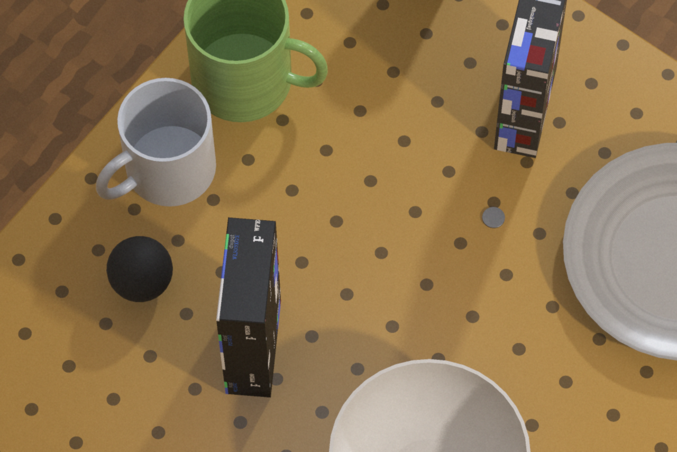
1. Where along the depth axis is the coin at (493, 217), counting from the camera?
The camera is 2.27 metres from the coin at (493, 217).
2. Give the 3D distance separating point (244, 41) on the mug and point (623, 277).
Somewhere around 0.4 metres.
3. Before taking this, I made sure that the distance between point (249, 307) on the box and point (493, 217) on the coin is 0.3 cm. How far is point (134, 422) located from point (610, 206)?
Roughly 0.45 metres.
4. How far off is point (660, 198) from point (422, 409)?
0.29 metres or so.
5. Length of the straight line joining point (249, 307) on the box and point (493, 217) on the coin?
About 0.3 metres, going by the photo. Is 0.3 cm a typo?
